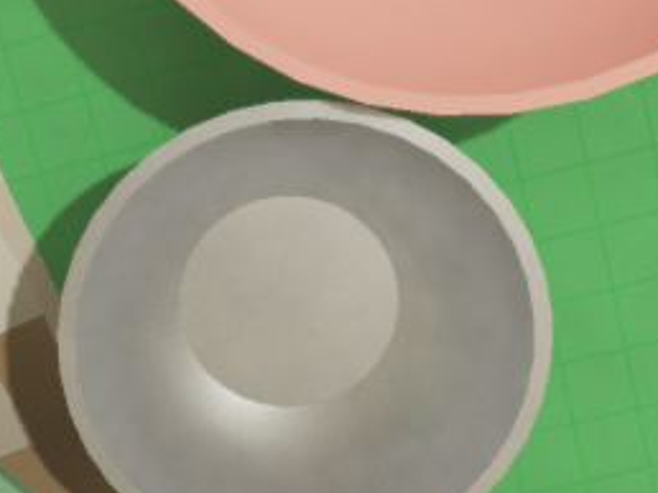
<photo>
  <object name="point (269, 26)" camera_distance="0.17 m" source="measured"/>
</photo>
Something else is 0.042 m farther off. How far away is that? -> It works out to 0.212 m.
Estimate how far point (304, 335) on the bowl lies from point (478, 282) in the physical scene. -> From point (304, 335) on the bowl to point (478, 282) it is 0.036 m.
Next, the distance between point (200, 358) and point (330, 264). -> The Euclidean distance from point (200, 358) to point (330, 264) measures 0.033 m.
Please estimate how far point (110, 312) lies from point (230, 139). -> Between point (110, 312) and point (230, 139), the distance is 0.041 m.
